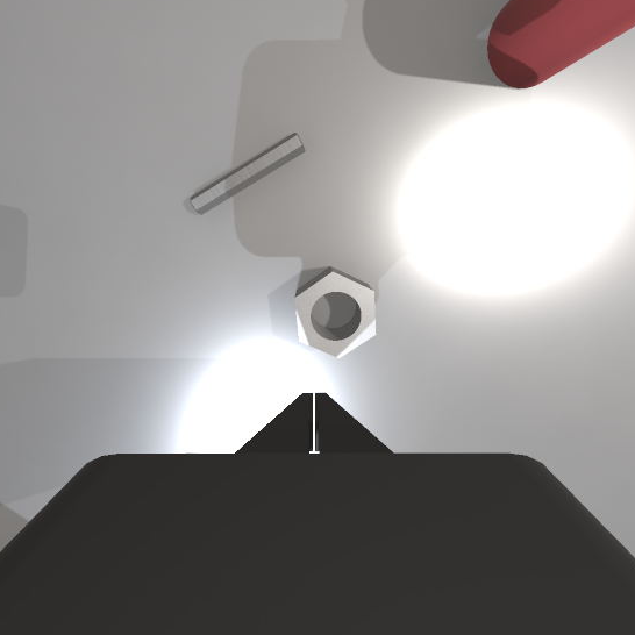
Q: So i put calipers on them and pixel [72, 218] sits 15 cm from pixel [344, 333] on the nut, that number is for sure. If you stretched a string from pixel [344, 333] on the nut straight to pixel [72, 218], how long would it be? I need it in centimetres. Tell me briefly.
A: The answer is 15 cm.
